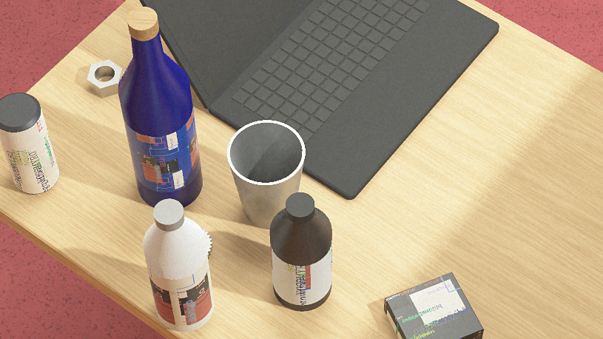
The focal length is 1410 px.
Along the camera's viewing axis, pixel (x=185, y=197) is 162 centimeters out.
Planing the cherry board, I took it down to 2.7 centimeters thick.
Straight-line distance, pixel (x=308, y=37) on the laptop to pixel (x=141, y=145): 32 centimeters.
